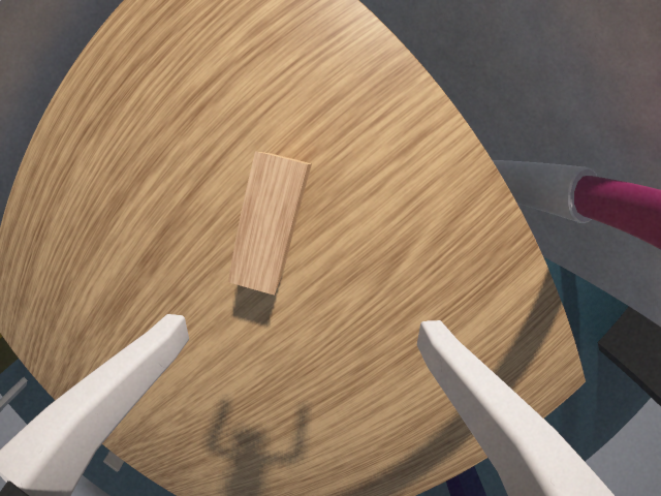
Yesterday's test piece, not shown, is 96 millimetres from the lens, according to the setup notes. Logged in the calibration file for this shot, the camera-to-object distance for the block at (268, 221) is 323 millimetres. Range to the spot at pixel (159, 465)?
608 millimetres

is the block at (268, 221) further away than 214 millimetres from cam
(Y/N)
Y

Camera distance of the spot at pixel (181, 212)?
407 millimetres

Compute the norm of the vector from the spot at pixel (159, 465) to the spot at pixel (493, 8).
1397 millimetres

